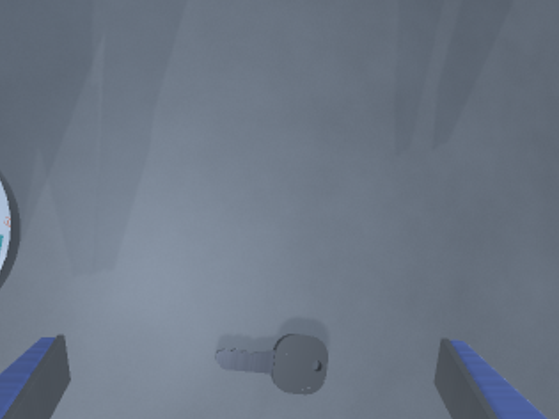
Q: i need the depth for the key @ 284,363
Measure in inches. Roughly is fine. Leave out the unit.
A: 7
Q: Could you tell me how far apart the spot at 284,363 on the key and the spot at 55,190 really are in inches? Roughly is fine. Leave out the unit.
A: 4
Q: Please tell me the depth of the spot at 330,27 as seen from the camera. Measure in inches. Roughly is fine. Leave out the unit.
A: 8
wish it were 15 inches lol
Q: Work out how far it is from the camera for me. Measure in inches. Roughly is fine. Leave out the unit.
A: 8
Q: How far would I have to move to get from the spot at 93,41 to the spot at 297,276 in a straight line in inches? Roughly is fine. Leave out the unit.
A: 4
